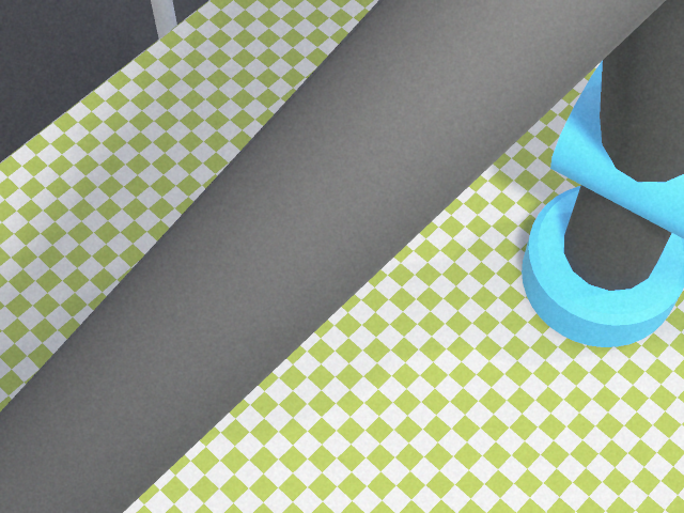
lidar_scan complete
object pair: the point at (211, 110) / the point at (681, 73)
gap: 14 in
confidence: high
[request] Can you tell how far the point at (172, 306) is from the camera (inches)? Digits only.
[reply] 11.8
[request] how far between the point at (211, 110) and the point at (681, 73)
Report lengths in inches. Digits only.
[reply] 14
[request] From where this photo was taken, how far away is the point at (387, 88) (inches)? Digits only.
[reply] 10.5
